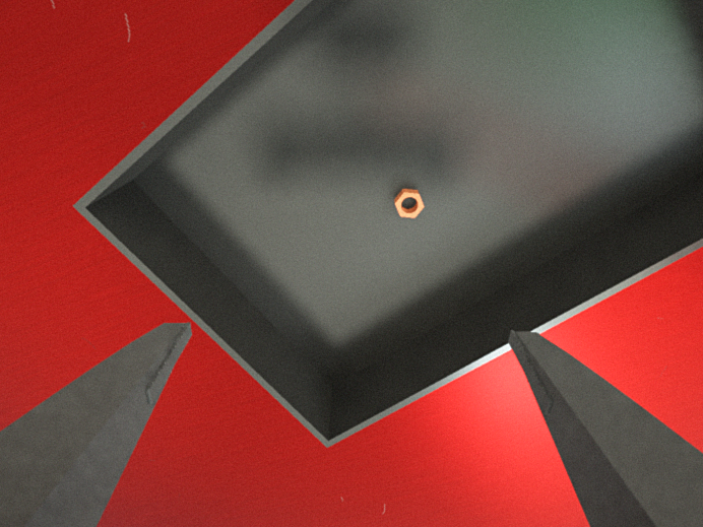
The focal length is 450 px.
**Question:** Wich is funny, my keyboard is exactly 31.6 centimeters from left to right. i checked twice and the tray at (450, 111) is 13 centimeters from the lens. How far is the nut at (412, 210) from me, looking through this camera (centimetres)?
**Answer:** 14 centimeters

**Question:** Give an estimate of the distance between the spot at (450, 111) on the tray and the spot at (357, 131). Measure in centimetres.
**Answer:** 2.7 centimeters

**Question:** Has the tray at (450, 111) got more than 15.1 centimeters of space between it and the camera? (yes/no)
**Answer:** no

